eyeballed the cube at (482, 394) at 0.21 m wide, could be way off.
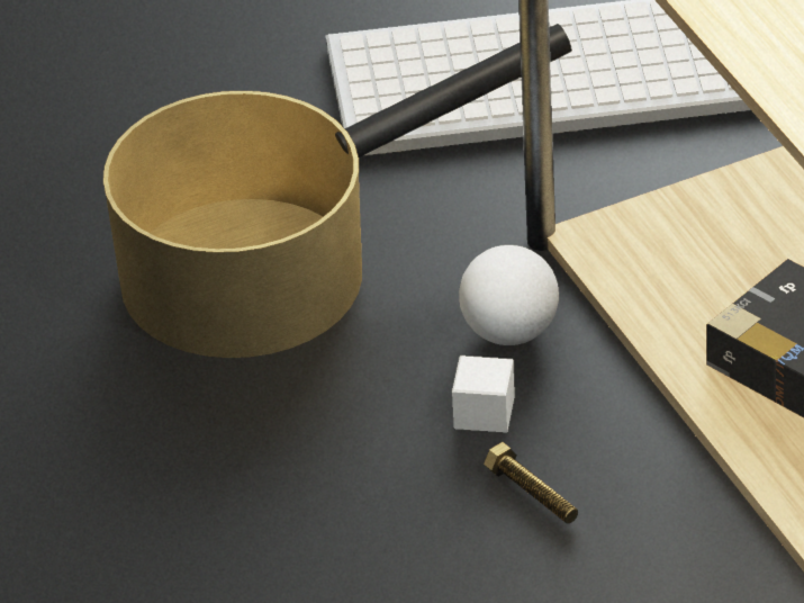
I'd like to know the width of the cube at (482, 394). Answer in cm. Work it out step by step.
Distance from the camera ≈ 273.1 cm
Edge pixels: (452, 392), (514, 396)
Apparent size = √((514 − 452)² + (396 − 392)²) = 62 px
Focal length ≈ 4200 px
True size = distance from the camera × apparent size ÷ focal length = 273.1 × 62 ÷ 4200 = 4.0 cm
